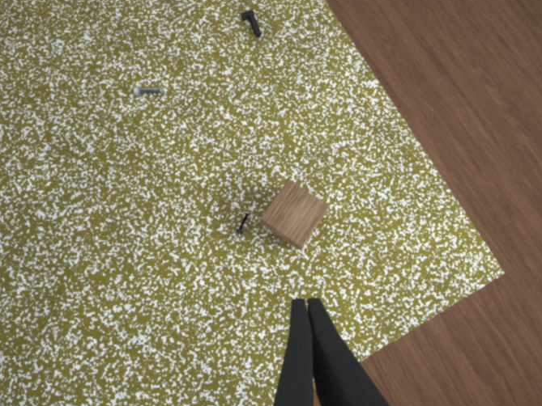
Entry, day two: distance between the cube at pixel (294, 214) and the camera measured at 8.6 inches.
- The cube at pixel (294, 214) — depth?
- 8.6 inches
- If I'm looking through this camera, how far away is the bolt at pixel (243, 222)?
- 10 inches
